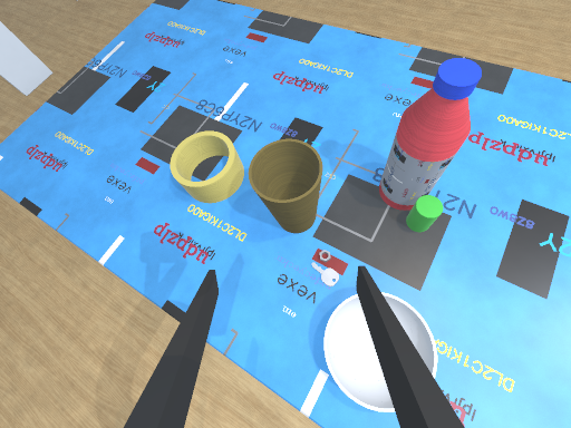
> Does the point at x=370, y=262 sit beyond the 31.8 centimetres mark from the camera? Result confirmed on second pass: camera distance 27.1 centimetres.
no
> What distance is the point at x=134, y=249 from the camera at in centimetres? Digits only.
31.2
